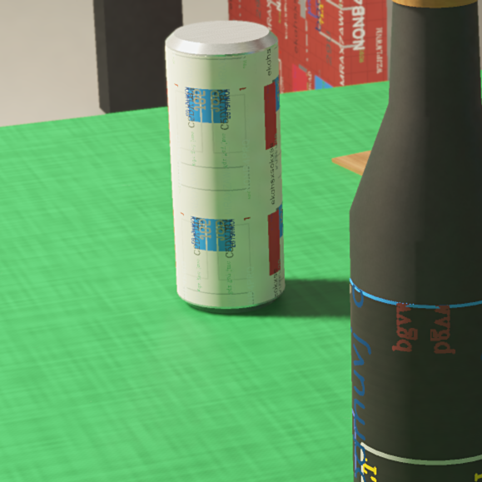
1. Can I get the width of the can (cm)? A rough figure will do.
About 5 cm.
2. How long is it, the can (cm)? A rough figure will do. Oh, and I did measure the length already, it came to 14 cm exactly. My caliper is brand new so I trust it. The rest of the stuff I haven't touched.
14 cm end to end.
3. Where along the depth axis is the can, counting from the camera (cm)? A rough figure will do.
Depth: 98 cm.
